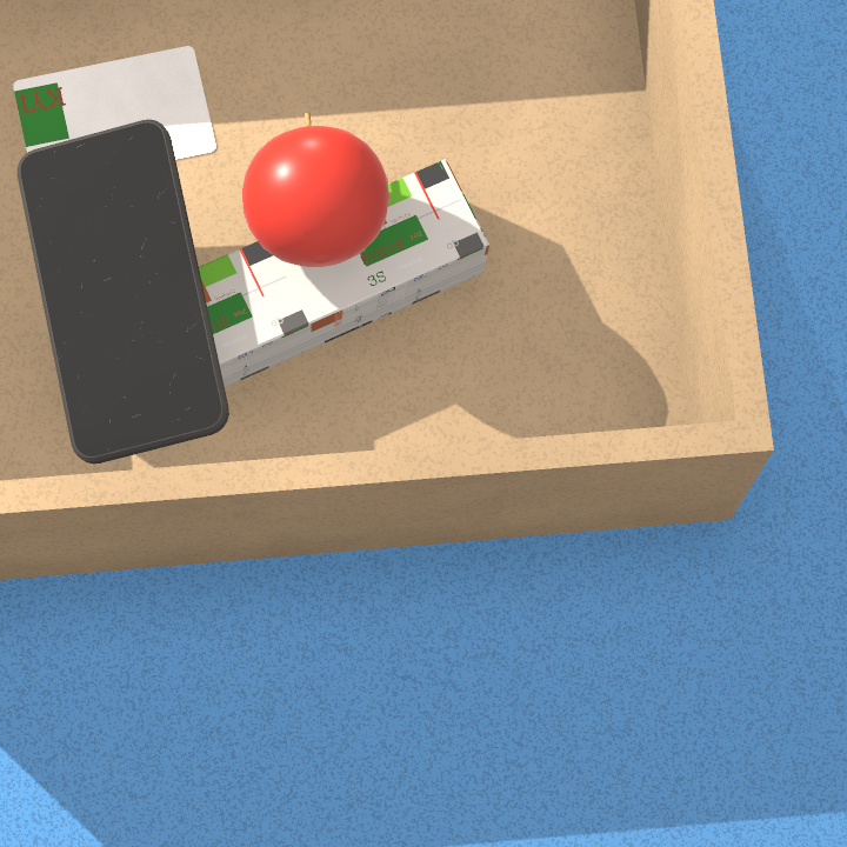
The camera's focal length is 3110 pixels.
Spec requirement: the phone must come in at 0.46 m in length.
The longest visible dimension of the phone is 0.15 m.
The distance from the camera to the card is 1.44 m.
